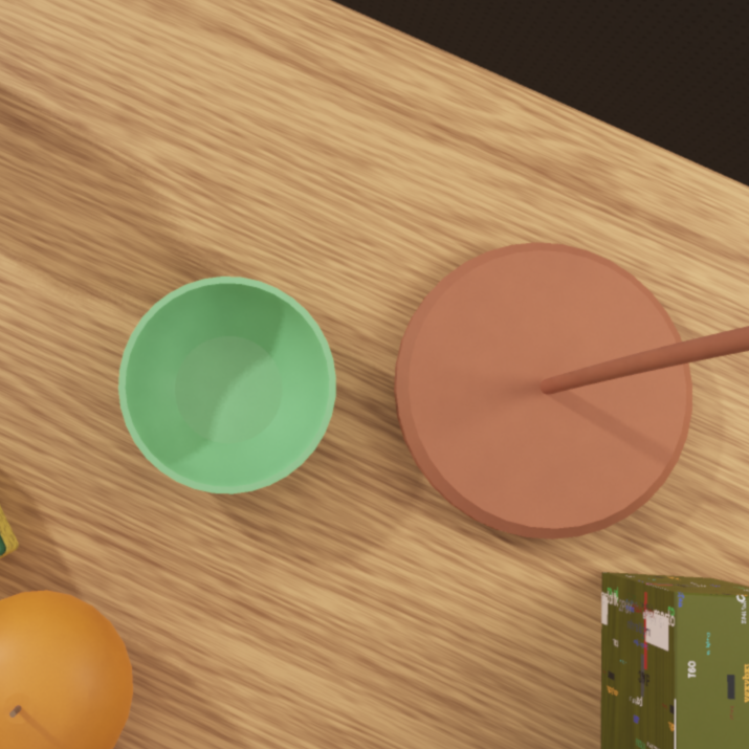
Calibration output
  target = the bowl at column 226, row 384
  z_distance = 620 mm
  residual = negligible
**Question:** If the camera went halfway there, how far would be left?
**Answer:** 310 mm

